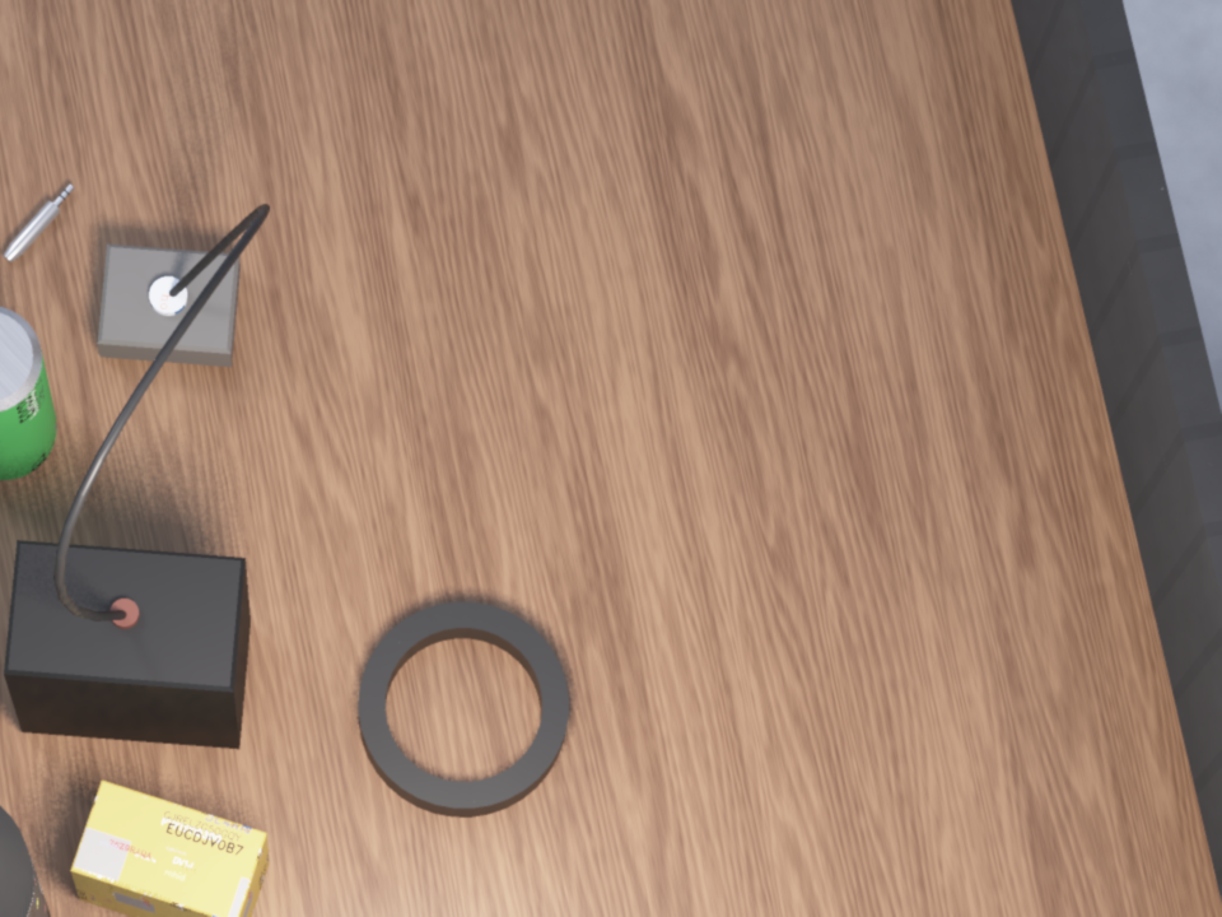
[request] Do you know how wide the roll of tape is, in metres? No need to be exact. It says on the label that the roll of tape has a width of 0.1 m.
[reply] 0.1 m
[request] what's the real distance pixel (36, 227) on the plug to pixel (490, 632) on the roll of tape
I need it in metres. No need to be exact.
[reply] ~0.3 m
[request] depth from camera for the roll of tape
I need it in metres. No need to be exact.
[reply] ~2.4 m
